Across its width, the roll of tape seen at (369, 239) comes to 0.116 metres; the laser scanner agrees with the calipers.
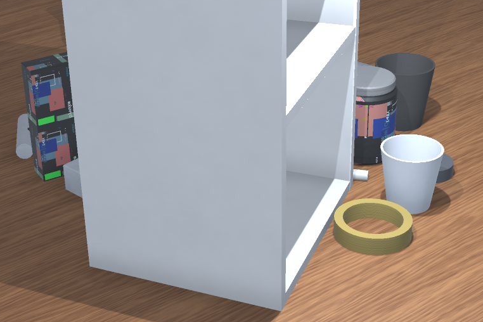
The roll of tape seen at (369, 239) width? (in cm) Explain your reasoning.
Actual size = 11.6 cm, as given
Answer: 11.6 cm
